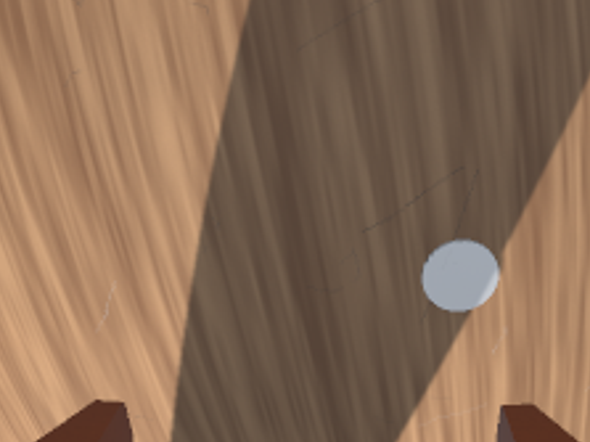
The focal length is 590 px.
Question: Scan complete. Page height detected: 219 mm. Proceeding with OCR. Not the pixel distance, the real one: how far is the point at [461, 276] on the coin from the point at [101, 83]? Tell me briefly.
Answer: About 121 mm.

